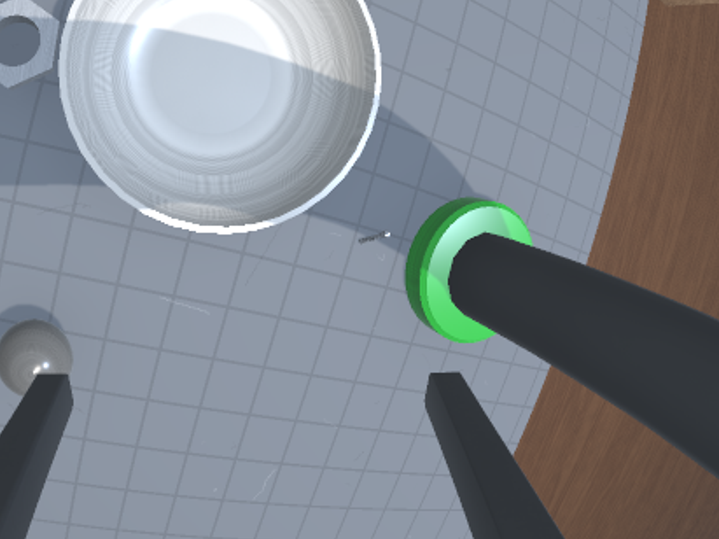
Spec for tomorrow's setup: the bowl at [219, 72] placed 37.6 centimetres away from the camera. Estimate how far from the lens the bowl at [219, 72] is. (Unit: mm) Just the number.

284

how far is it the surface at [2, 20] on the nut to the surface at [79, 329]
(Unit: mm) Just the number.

161

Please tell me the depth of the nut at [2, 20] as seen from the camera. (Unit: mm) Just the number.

220

